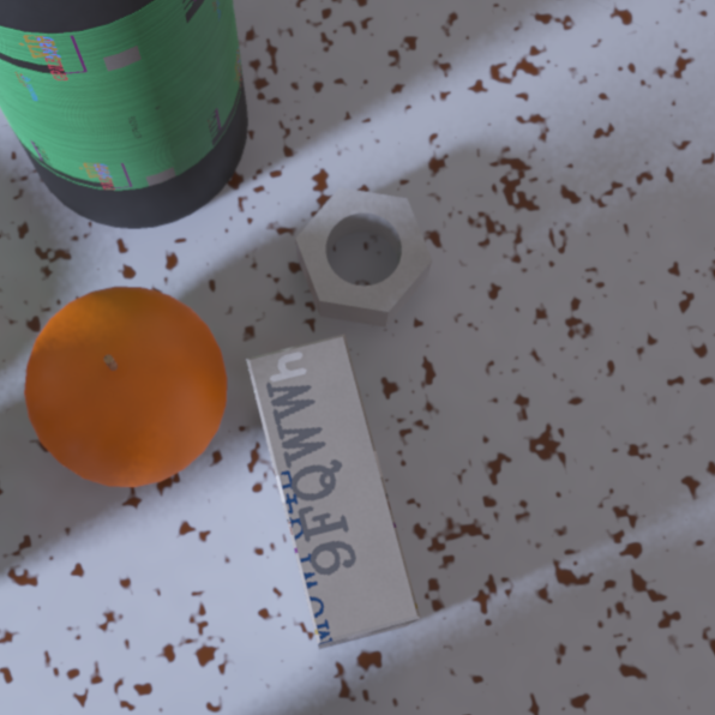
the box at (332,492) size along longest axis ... 8 cm
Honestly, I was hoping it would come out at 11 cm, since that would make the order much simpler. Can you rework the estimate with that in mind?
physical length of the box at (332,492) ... 8 cm
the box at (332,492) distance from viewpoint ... 39 cm
